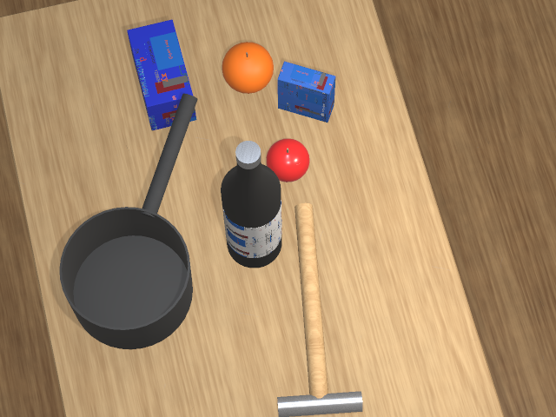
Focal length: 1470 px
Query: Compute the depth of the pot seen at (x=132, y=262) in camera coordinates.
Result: The camera depth at the pot seen at (x=132, y=262) is 2.01 m.
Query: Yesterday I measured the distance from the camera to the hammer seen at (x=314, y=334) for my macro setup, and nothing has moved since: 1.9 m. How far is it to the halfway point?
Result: Going by the figure you gave, it's 0.95 m.
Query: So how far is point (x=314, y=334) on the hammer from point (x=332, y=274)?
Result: The distance from point (x=314, y=334) on the hammer to point (x=332, y=274) is 0.1 m.
